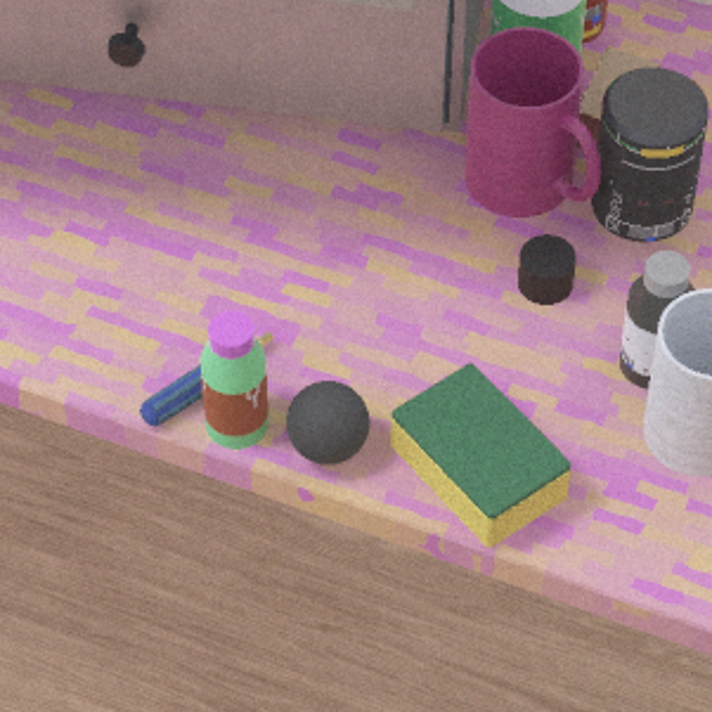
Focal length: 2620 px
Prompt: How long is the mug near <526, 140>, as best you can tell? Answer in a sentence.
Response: My estimate is 0.13 meters.

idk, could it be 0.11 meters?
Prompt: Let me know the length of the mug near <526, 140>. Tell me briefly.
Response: Roughly 0.13 meters at its longest.

